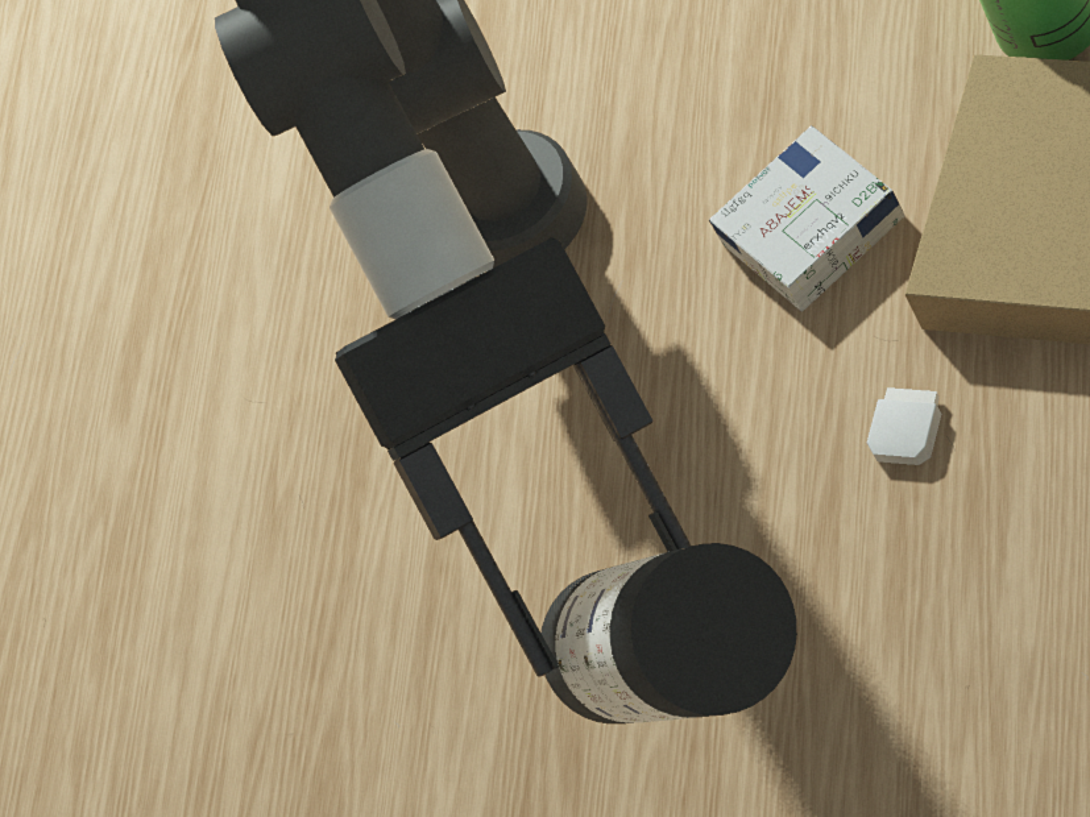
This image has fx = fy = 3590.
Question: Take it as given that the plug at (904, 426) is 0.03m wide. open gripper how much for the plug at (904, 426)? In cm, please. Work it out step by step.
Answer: Real span ≈ 3.0 cm (from the question)
No estimate is needed, so the answer is 3.0 cm.
